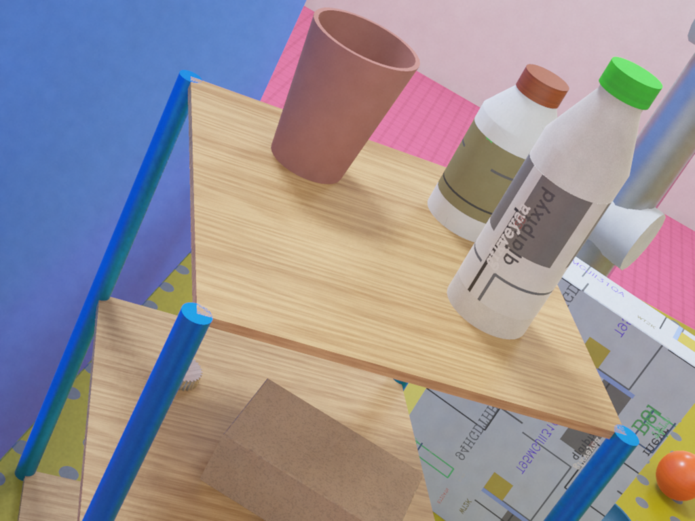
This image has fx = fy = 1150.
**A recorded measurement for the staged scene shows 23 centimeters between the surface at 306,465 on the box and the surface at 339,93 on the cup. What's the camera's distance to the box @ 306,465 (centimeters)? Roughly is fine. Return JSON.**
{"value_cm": 71}

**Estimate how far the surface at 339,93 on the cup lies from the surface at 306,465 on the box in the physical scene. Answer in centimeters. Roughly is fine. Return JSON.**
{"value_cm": 23}

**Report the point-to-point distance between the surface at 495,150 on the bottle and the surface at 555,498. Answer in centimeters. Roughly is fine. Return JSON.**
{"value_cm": 46}

